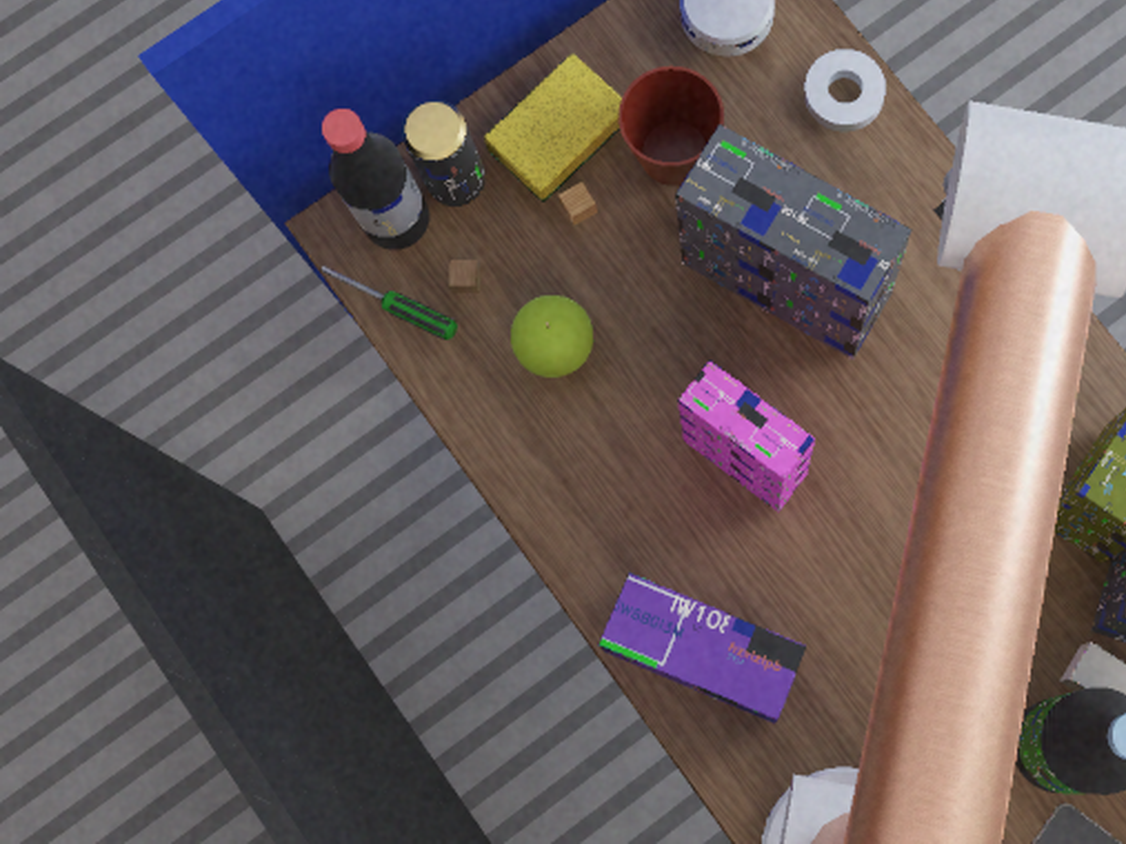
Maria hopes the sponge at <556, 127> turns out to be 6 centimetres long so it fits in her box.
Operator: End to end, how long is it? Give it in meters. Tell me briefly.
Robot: The span of the sponge at <556, 127> along its longest direction is 0.11 m.
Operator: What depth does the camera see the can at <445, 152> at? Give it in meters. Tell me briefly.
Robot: Along the camera's viewing axis, the can at <445, 152> is 1.49 m out.
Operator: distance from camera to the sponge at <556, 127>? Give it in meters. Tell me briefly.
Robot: Measured from the camera, the sponge at <556, 127> is 1.6 m away.
